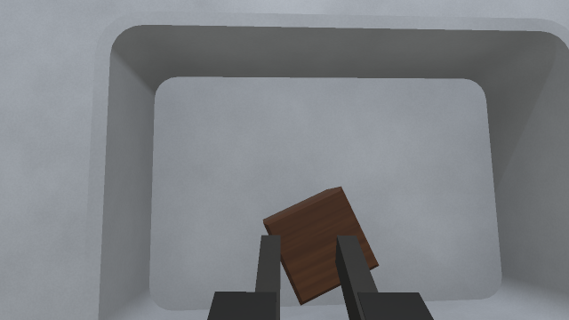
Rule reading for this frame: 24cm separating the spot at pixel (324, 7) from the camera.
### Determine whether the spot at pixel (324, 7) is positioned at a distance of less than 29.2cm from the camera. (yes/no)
Yes.

